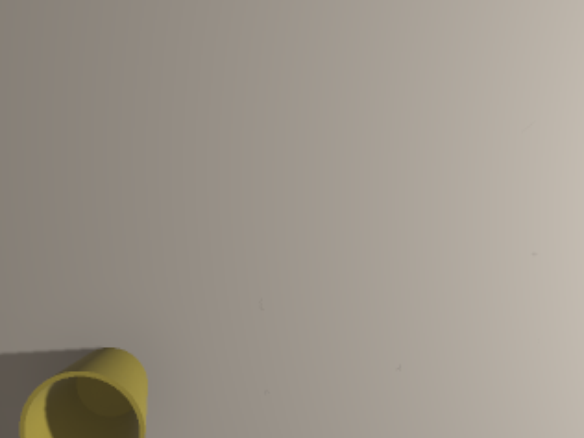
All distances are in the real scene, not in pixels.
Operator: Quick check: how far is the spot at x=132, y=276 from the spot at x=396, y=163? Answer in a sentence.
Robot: Going straight from the spot at x=132, y=276 to the spot at x=396, y=163 covers 183 mm.
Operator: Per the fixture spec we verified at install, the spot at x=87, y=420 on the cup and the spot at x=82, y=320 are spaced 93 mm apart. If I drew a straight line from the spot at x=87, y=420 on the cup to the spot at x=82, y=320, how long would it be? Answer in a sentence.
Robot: As the crow flies, the spot at x=87, y=420 on the cup to the spot at x=82, y=320 is 93 mm.
